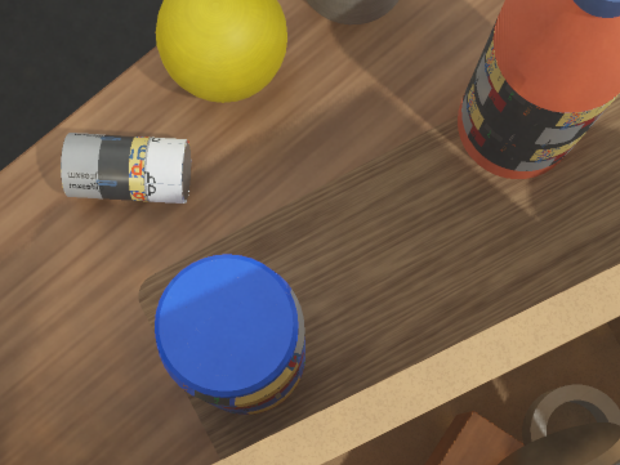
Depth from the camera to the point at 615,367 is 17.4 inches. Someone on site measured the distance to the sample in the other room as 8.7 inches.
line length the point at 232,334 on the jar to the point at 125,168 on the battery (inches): 5.3
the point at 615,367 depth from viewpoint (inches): 17.4
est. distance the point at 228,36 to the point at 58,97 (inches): 40.2
